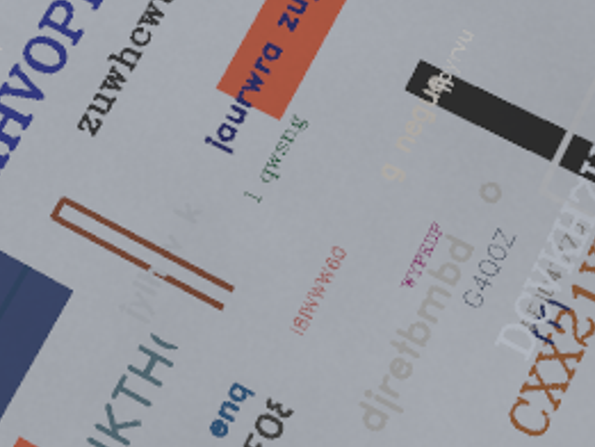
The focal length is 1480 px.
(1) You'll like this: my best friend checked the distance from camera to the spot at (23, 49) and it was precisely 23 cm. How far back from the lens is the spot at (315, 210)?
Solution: 22.4 cm.
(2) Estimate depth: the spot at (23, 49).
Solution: 23 cm.
